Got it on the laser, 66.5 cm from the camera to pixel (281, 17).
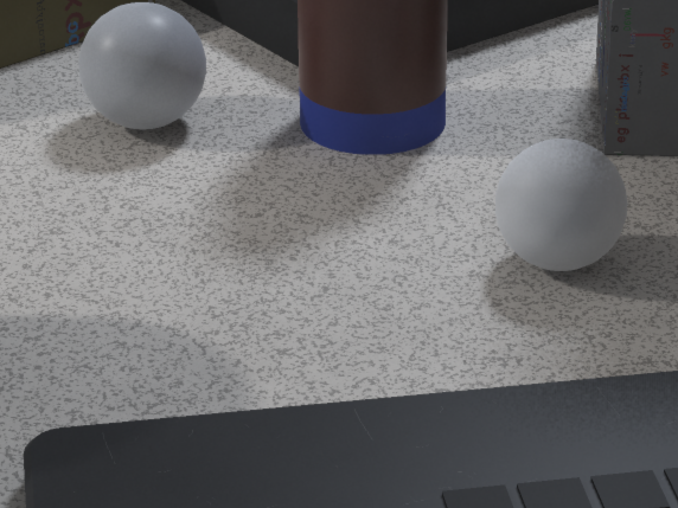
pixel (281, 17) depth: 66.5 cm
